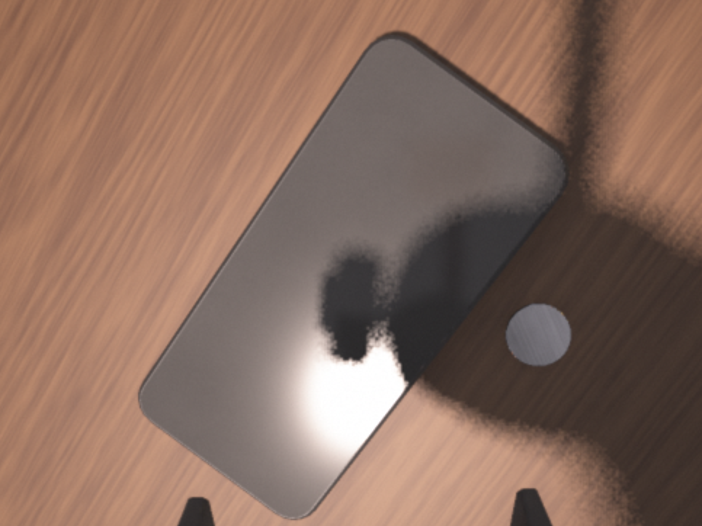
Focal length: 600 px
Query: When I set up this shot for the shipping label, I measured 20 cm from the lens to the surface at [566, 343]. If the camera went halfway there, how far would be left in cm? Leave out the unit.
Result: 10
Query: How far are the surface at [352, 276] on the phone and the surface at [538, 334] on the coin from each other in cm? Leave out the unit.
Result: 6.6
